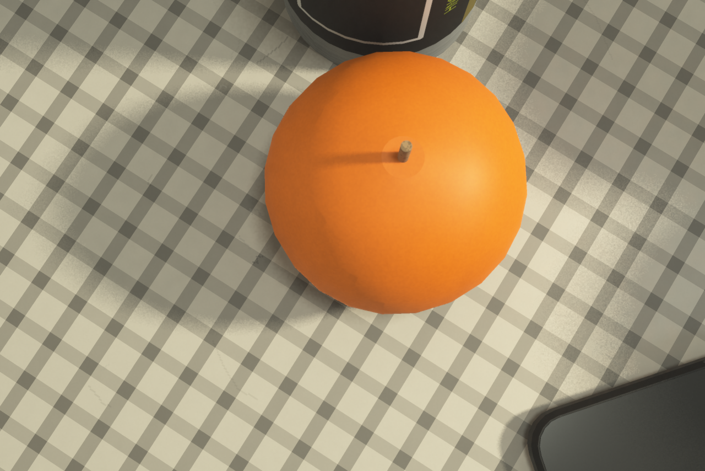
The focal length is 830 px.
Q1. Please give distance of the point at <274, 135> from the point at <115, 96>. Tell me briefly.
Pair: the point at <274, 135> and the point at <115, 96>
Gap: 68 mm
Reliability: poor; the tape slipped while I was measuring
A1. 67 mm or so.

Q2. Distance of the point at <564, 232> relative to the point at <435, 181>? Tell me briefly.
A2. Around 75 mm.

